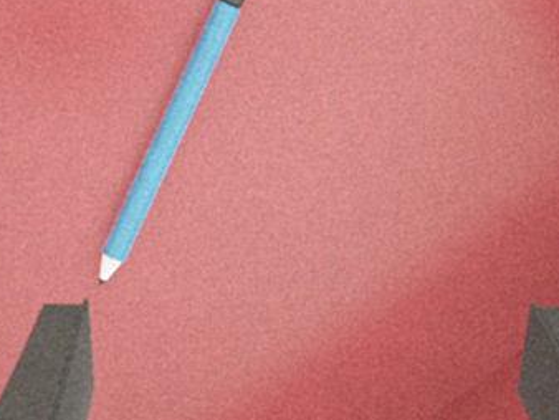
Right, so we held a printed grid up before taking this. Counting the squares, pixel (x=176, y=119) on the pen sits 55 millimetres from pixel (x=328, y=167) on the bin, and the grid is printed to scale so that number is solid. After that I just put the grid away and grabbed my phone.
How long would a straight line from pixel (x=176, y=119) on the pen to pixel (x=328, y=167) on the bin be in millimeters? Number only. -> 55
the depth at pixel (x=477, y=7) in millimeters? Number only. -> 295
